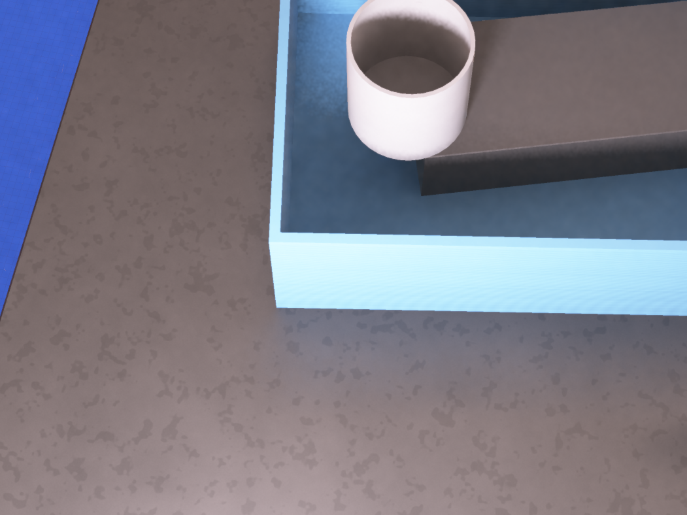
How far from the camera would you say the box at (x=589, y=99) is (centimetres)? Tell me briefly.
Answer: 112.5 centimeters or so.
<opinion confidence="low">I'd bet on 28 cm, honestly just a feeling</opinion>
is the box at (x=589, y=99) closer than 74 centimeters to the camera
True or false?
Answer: False.
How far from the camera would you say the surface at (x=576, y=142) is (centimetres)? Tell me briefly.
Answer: 111.2 centimeters.
